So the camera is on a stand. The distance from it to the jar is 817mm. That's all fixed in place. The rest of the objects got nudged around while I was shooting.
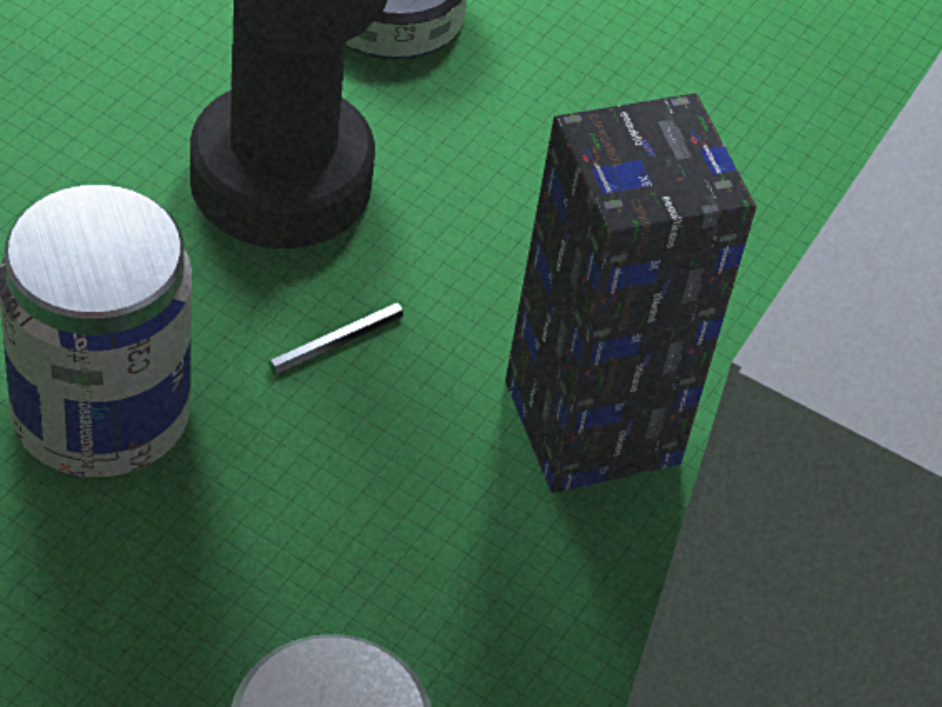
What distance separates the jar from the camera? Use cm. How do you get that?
Distance from the camera = 81.7 cm (given)
Answer: 81.7 cm
